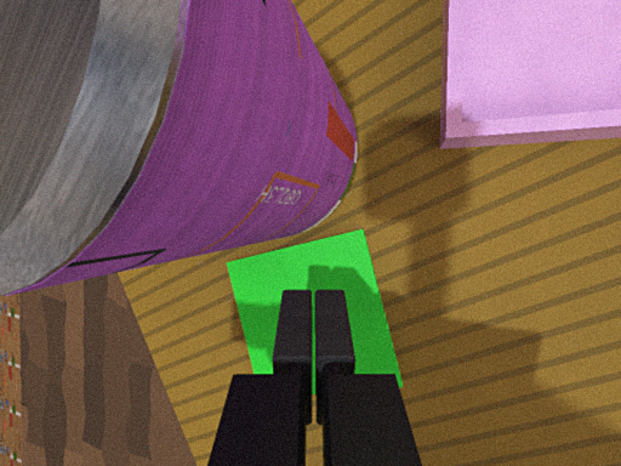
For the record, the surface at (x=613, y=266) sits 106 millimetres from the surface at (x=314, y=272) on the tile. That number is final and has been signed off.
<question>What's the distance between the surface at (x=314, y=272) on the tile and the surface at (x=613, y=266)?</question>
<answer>106 millimetres</answer>
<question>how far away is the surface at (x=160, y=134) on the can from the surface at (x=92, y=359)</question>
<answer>Roughly 210 millimetres</answer>
